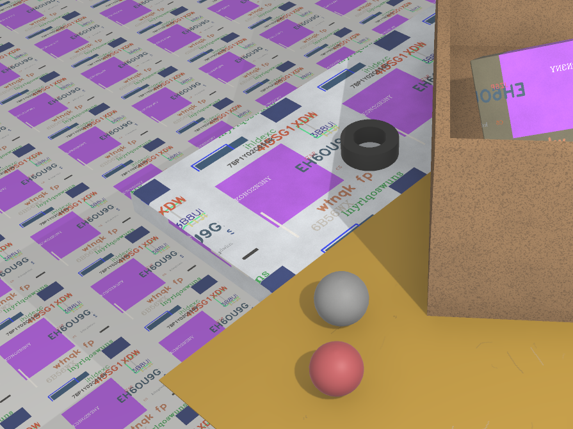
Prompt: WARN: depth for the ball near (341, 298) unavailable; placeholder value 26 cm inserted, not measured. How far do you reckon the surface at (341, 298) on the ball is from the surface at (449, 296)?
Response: 8.5 cm

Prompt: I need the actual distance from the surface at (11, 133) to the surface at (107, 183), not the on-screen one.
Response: 28.2 cm

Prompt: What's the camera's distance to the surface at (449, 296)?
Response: 71.7 cm

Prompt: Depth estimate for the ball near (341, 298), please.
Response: 70.4 cm

